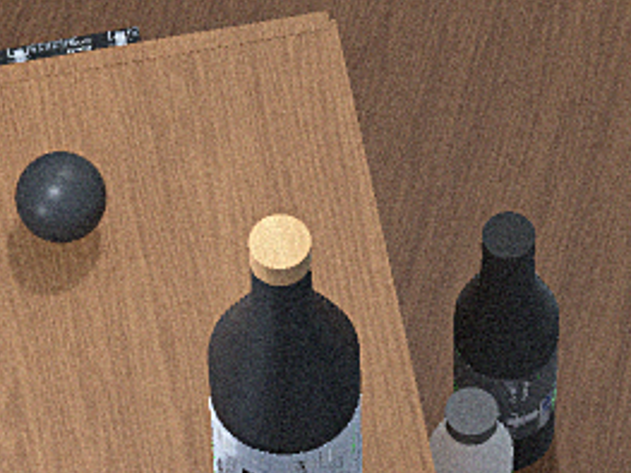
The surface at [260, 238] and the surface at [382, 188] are 2.5 feet apart.
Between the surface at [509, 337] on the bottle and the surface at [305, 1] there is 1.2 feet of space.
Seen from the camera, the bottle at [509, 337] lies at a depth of 11.9 feet.
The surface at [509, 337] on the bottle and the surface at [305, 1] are 1.2 feet apart.
